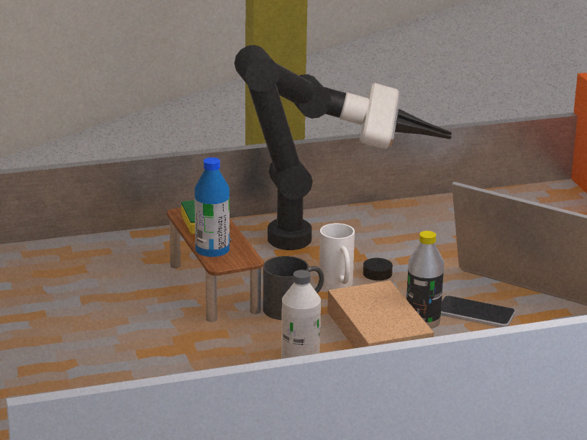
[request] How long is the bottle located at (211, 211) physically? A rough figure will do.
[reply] 0.2m.
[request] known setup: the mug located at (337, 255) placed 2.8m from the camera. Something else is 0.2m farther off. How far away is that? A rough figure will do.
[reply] 3m.
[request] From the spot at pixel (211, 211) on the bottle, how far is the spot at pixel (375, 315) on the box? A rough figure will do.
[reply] 0.3m.
